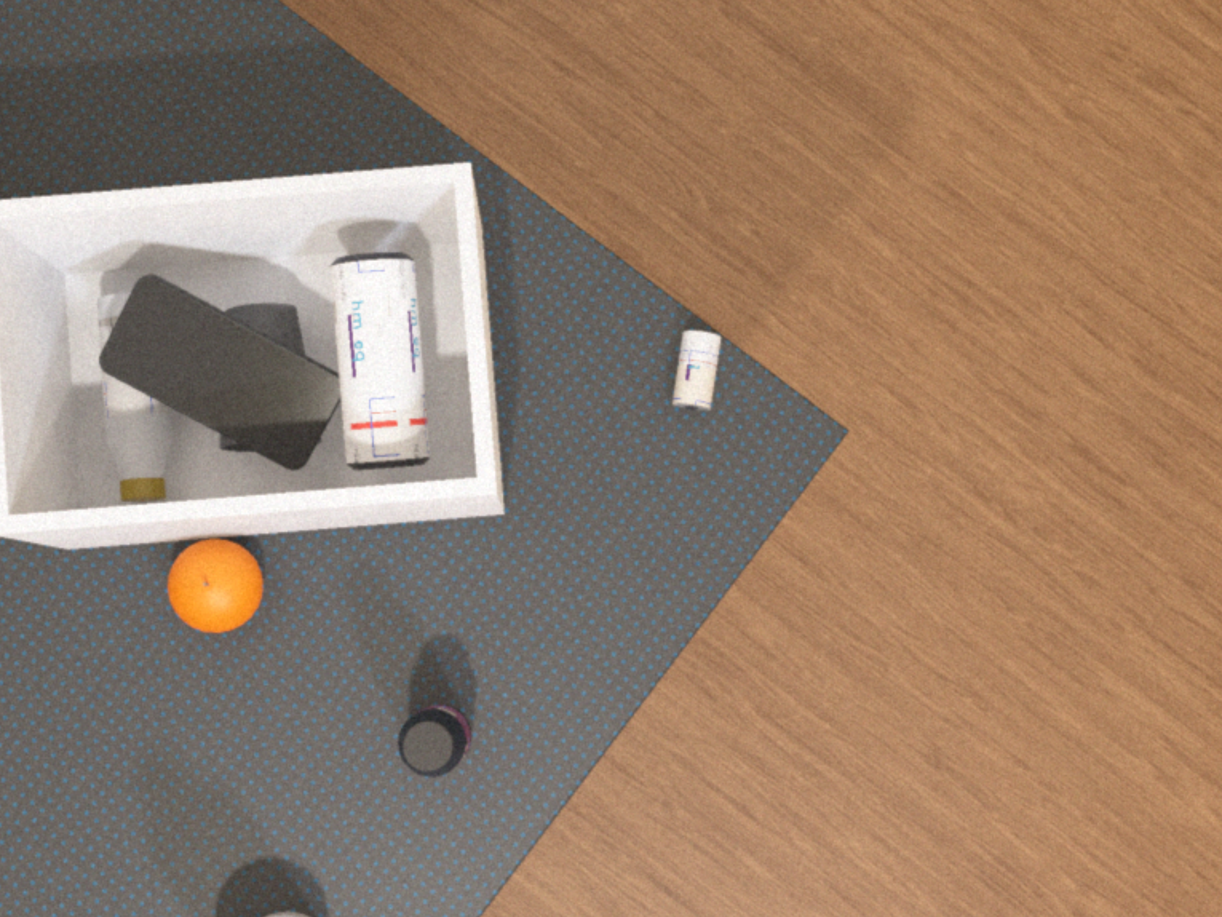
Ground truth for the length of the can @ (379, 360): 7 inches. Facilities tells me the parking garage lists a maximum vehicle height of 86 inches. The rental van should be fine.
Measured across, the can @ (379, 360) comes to 2.7 inches.
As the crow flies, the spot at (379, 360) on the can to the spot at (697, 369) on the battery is 12 inches.
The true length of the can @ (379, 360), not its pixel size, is 7 inches.
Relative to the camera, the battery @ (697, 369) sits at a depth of 64.4 inches.
